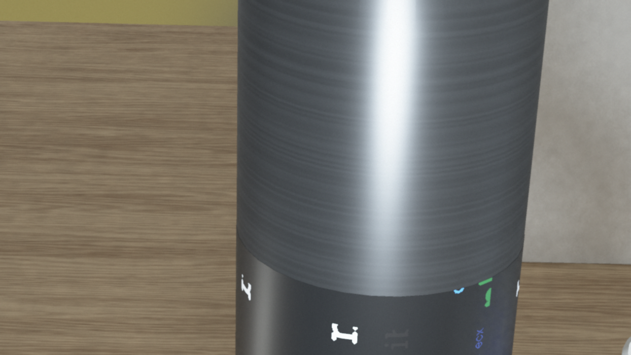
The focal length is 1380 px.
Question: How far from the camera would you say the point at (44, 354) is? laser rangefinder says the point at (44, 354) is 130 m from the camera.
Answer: Roughly 125.5 inches. The 130 m figure must have the wrong number or unit.

